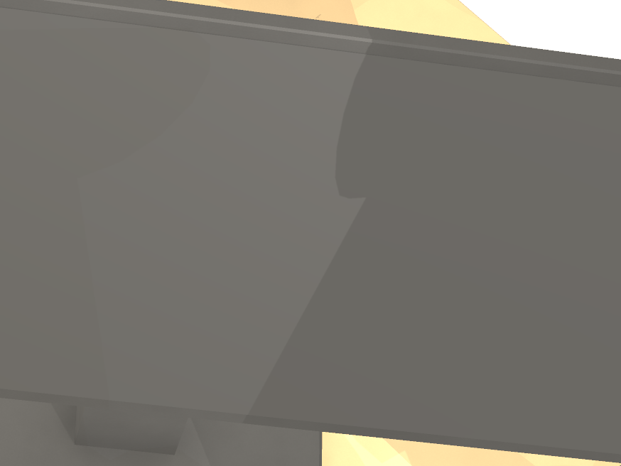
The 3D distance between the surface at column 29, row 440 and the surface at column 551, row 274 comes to 13 in.
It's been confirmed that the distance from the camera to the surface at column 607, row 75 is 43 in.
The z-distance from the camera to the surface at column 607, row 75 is 43 in.
